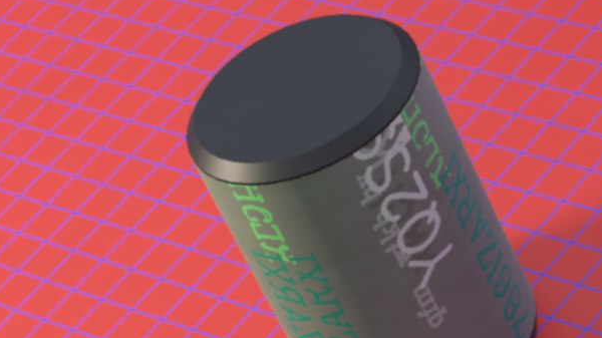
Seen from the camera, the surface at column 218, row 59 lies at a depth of 120.9 cm.
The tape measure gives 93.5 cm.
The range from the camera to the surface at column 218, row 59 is 93.5 cm.
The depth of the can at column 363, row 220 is 74.3 cm.
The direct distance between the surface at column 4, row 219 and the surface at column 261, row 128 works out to 18.5 cm.
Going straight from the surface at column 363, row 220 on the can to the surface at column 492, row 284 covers 4.4 cm.
